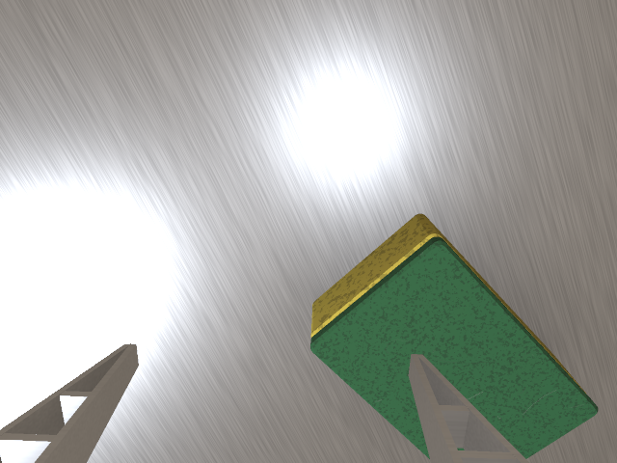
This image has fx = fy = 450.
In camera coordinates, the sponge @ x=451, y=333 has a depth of 5.9 inches.
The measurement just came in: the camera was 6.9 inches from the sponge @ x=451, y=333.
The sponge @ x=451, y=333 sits 6.9 inches from the camera.
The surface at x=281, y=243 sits 8.2 inches from the camera.
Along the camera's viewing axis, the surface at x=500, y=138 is 7.4 inches out.
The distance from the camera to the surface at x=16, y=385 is 9.3 inches.
